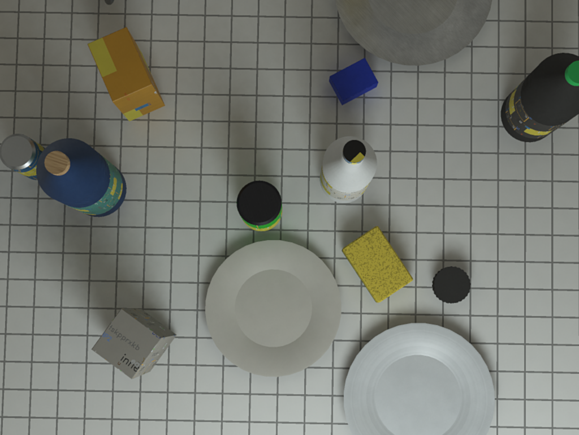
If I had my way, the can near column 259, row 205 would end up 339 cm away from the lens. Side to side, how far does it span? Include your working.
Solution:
Distance from the camera ≈ 160.9 cm
Opposite edges: (237, 205), (281, 205)
Span in the image = 281 - 237 = 44 px
Focal length ≈ 1110 px
Actual span = distance from the camera · span in the image / focal length = 160.9 · 44 / 1110 = 6.4 cm
